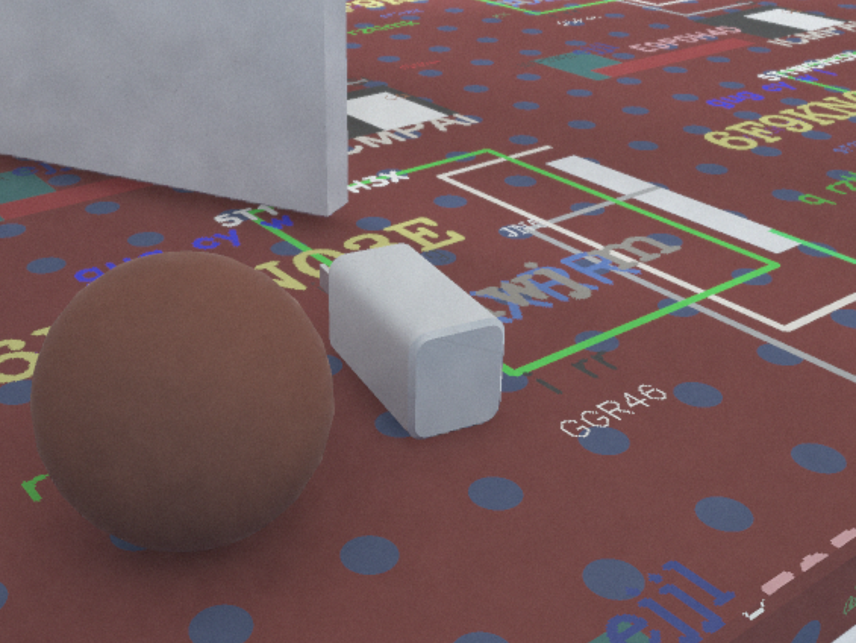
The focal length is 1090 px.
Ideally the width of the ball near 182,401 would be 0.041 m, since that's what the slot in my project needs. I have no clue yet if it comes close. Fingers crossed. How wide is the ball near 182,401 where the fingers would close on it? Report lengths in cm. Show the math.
Depth ≈ 19.6 cm
Edges: (31, 401), (332, 401)
Span in the image = 332 - 31 = 301 px
Physical span = depth × span in the image / focal length = 19.6 × 301 / 1090 = 5.4 cm
